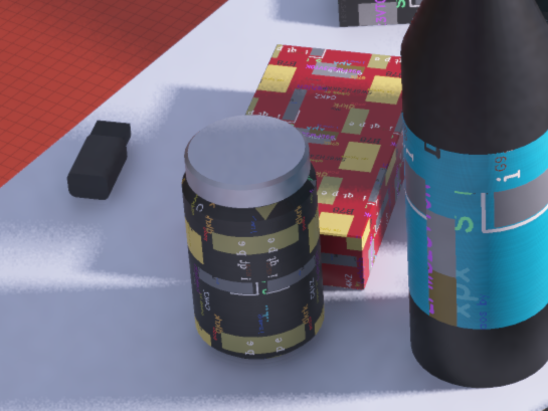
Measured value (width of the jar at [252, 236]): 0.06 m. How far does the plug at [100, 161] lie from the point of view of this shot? 1.33 m.
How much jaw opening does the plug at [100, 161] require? 0.02 m wide.
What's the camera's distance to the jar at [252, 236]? Depth: 1.17 m.
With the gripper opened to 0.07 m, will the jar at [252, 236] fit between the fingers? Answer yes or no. Yes
